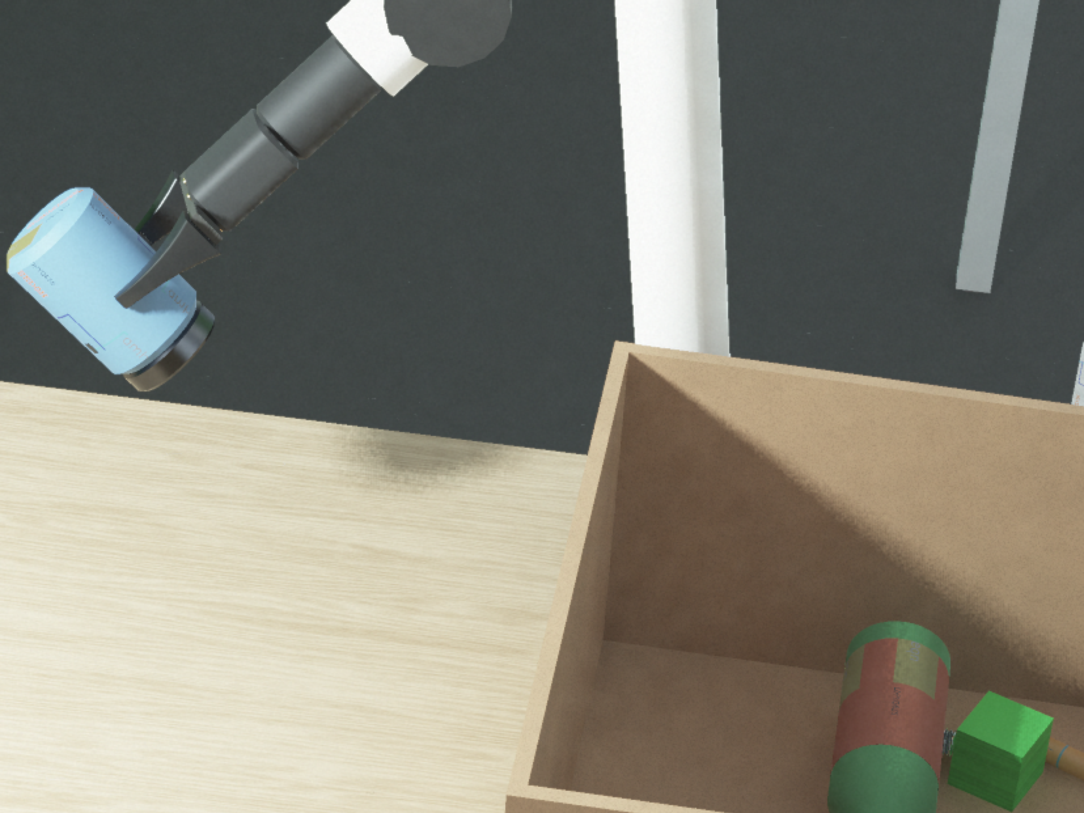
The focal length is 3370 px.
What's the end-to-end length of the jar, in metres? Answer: Looks like 0.12 metres.
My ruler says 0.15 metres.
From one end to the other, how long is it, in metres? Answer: 0.15 metres end to end.
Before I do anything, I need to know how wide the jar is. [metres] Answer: 0.08 metres
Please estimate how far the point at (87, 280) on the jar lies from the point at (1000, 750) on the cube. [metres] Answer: 0.75 metres
